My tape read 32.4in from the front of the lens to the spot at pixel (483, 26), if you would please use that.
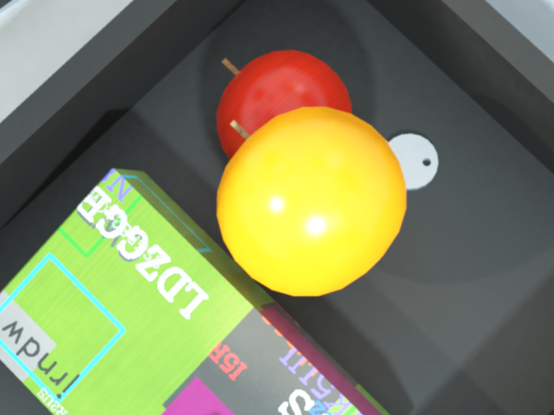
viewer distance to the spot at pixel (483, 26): 32.4in
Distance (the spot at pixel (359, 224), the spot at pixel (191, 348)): 4.9in
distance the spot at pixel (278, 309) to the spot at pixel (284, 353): 2in
